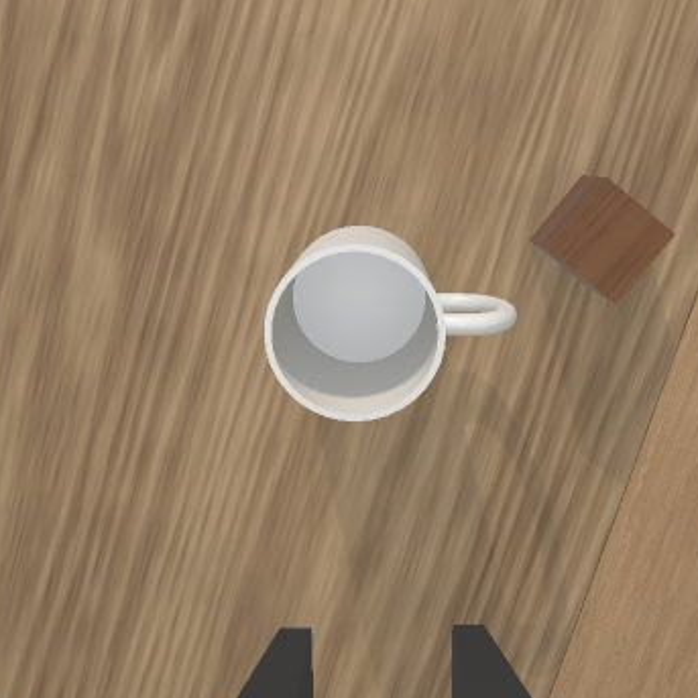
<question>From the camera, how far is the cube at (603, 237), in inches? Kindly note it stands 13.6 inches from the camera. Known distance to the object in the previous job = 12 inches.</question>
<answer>13.6 inches</answer>
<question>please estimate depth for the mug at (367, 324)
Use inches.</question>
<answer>About 15.8 inches</answer>
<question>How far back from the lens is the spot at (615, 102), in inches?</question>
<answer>About 14.6 inches</answer>
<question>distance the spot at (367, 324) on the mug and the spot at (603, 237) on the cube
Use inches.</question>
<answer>About 5.1 inches</answer>
